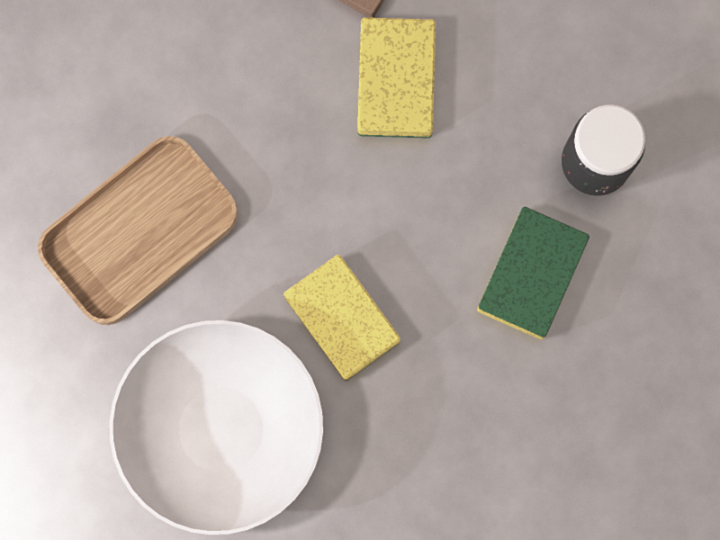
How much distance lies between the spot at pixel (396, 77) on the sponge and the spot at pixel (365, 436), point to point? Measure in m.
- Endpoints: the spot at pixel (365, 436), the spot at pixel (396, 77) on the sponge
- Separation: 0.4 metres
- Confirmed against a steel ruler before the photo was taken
0.4 metres
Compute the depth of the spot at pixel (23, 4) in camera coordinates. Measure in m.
2.11 metres
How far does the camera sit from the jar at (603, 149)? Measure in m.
1.94 metres
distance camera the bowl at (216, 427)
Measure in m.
2.03 metres
